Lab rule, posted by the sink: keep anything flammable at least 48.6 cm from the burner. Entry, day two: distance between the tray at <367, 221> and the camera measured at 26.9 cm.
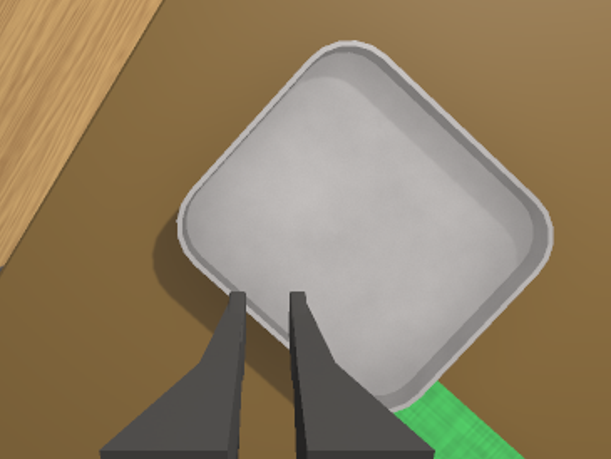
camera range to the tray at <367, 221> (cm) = 26.9
